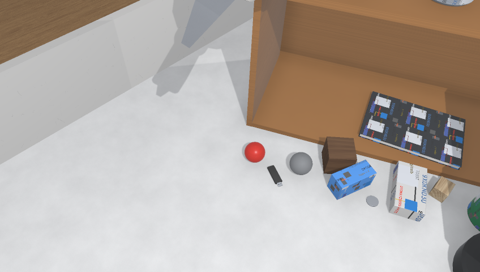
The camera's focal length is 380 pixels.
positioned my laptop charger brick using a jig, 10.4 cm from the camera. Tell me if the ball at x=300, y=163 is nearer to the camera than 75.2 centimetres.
Yes

